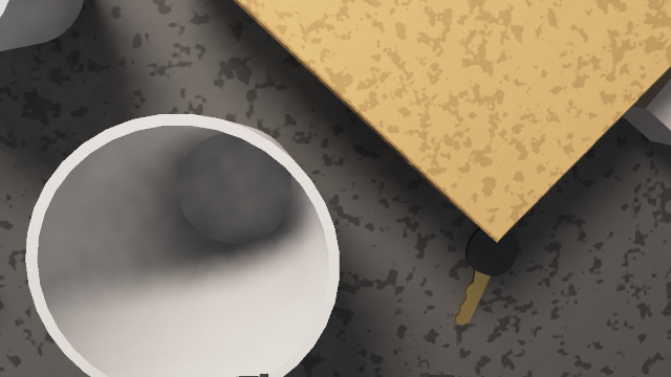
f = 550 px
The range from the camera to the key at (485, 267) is 27 cm.
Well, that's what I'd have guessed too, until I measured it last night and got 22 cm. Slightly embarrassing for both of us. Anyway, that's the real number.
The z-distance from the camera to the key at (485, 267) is 22 cm.
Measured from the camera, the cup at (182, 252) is 19 cm away.
